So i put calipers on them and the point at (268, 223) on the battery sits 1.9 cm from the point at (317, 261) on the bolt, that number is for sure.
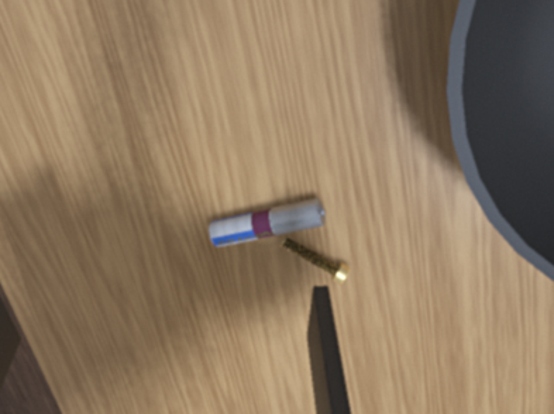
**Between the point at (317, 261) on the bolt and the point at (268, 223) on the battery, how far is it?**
The answer is 1.9 cm.

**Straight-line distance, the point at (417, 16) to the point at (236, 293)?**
It comes to 9.6 cm.

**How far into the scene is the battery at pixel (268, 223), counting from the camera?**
Depth: 13.8 cm.

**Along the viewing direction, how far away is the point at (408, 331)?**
Depth: 15 cm.

